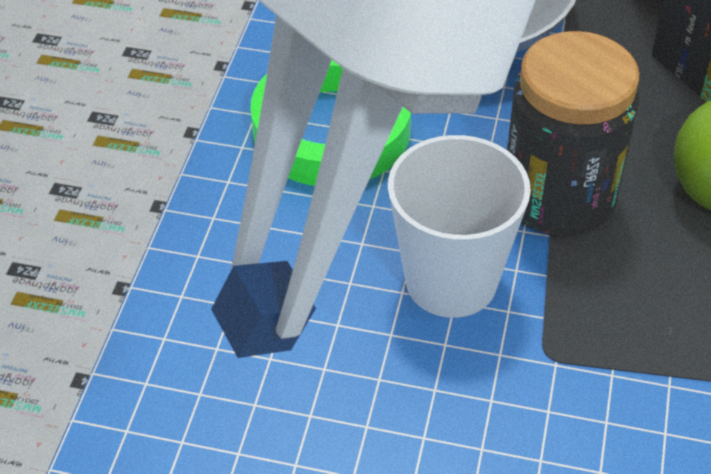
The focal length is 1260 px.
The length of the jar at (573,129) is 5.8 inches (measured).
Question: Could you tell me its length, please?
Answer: 5.8 inches.

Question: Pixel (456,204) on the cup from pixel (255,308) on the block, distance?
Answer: 18 inches.

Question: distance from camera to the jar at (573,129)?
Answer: 33.4 inches.

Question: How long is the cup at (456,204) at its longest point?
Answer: 4.9 inches.

